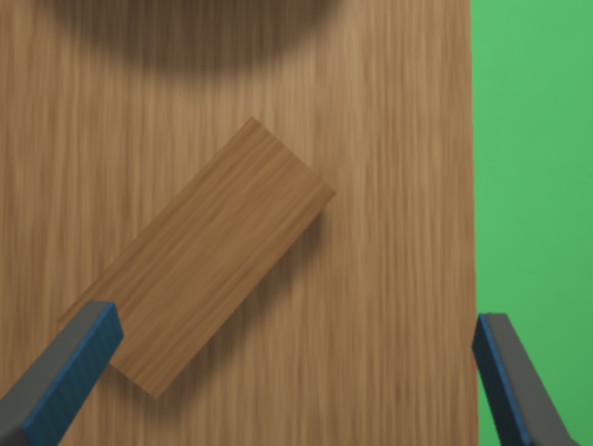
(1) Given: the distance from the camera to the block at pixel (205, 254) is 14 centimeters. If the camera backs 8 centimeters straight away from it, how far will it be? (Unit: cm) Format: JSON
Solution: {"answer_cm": 22}
